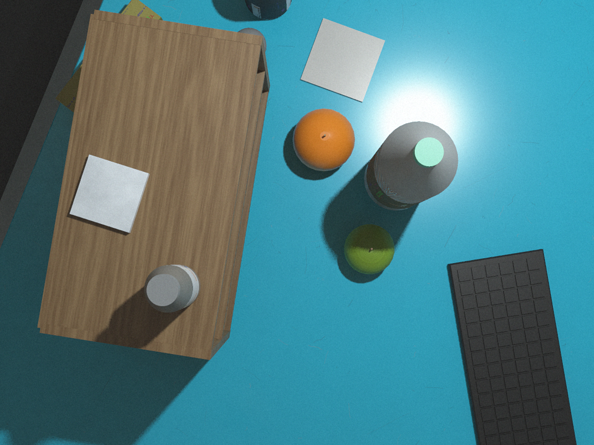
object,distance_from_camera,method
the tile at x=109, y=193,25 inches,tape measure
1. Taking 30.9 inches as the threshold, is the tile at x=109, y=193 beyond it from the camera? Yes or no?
no
